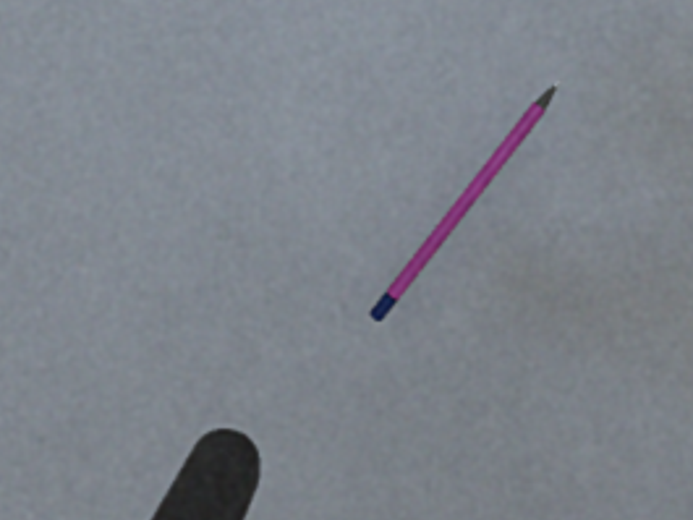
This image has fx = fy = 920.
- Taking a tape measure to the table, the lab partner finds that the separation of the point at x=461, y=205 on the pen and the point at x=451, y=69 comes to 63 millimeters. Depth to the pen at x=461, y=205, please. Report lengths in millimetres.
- 421 millimeters
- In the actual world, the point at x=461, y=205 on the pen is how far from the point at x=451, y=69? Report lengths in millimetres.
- 63 millimeters
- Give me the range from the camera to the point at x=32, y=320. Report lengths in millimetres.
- 460 millimeters
